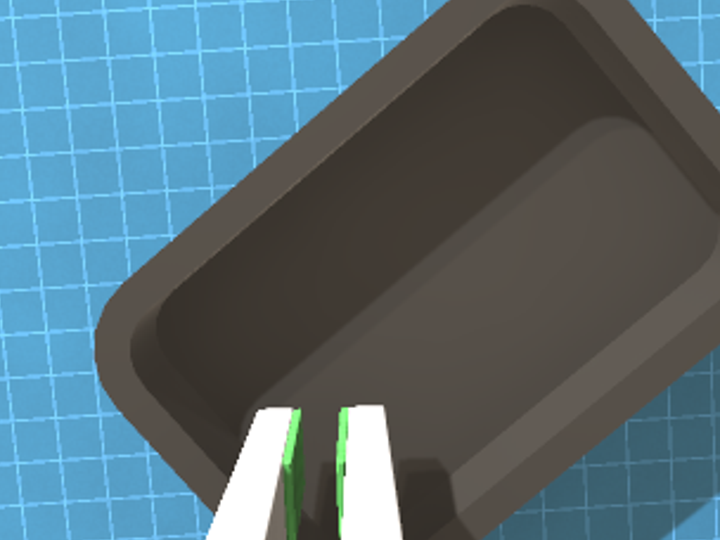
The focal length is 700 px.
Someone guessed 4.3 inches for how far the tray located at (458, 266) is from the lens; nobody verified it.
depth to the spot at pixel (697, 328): 4.7 inches
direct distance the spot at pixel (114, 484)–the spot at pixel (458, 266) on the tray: 3.2 inches
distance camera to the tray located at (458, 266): 5.2 inches
